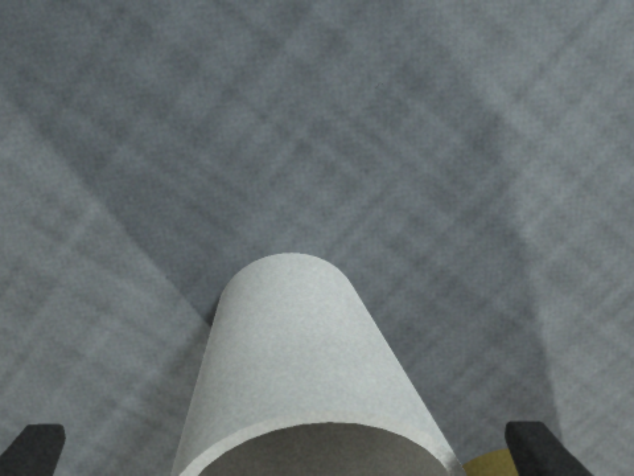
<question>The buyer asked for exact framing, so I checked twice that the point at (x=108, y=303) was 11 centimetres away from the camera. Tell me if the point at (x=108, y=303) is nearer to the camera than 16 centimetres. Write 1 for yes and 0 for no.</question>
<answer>1</answer>
